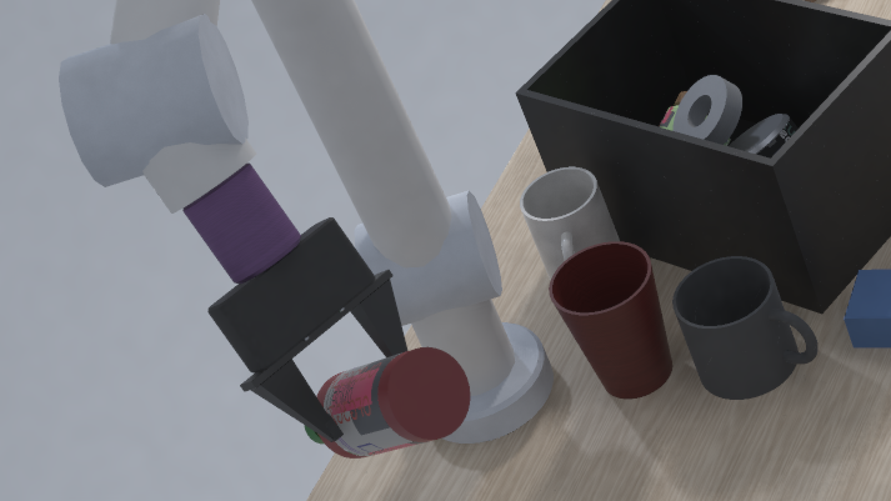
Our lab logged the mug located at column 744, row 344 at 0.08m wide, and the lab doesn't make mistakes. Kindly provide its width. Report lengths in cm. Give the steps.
True size = 8.0 cm (given)
So the width is 8.0 cm.
